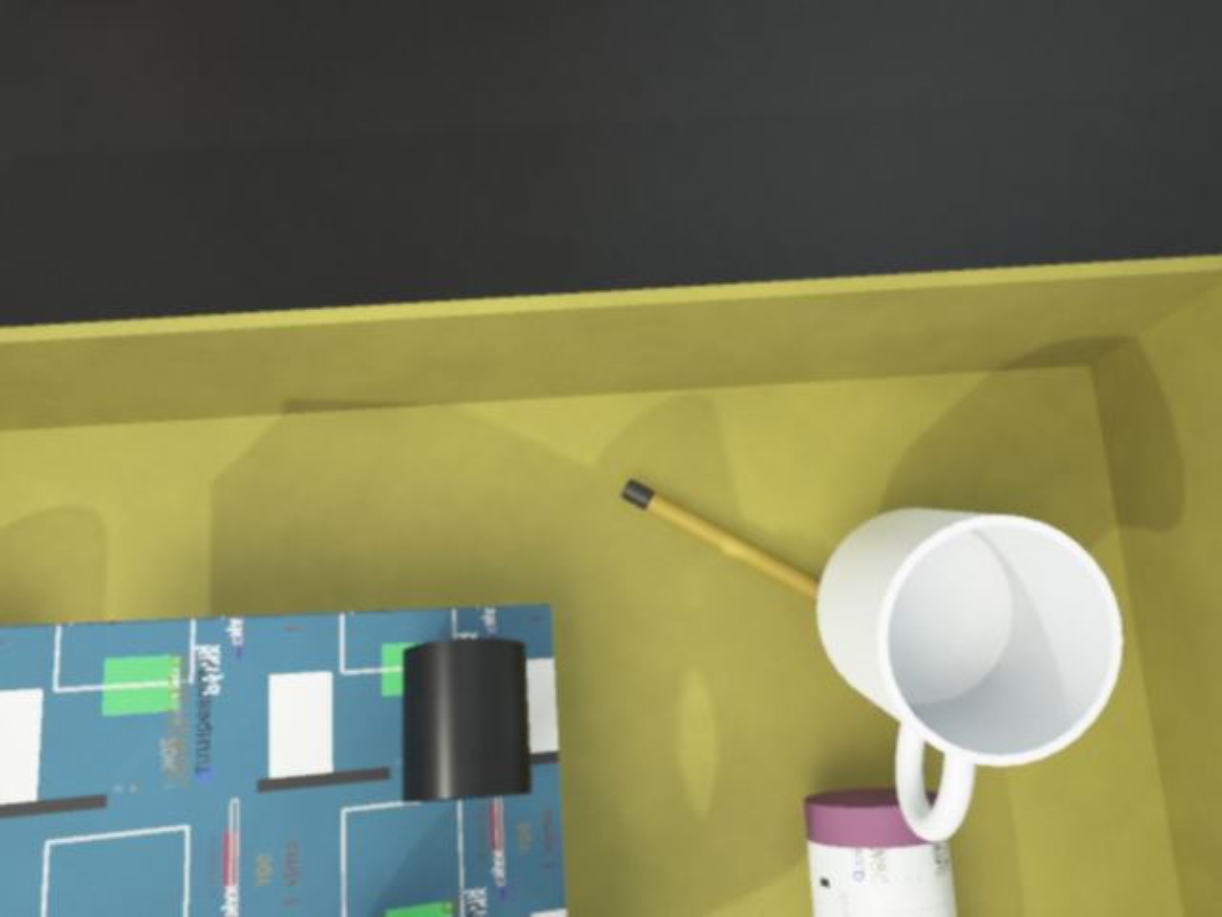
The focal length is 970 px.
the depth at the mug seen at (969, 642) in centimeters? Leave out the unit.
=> 39.8
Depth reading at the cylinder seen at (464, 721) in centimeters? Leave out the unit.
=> 32.3
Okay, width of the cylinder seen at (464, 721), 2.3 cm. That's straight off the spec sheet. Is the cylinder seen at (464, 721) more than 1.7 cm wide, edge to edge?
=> Yes.
